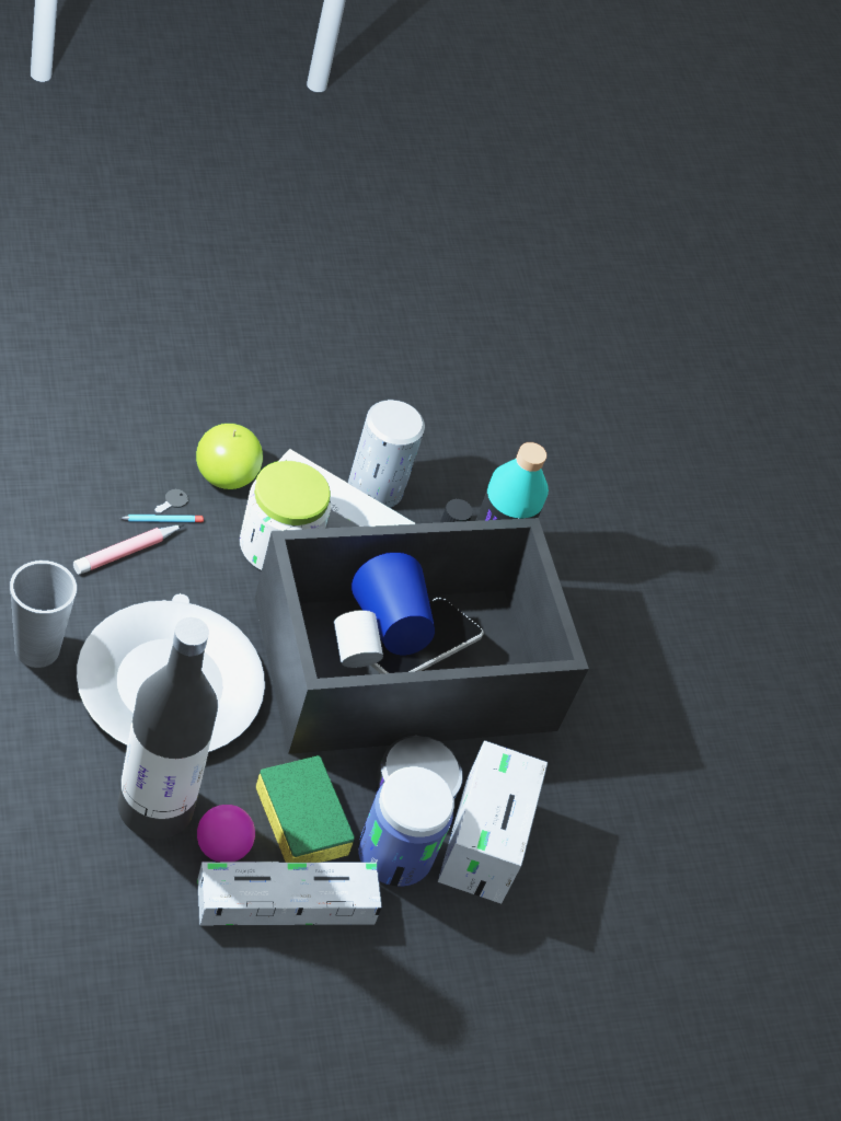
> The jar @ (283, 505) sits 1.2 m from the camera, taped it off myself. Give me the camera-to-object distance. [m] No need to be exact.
It's 1.2 m.
